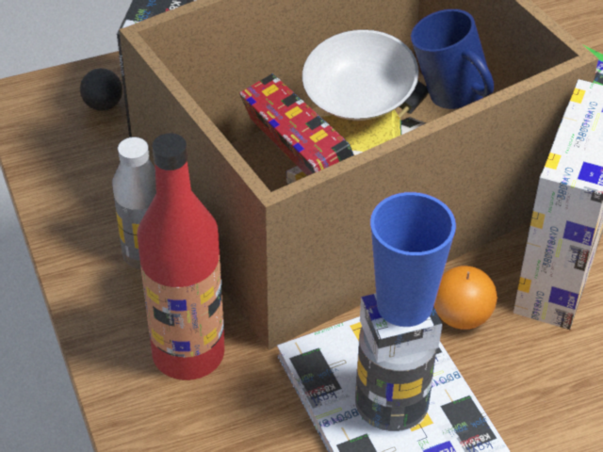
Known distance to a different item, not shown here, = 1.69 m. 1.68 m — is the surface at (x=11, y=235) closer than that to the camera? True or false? false
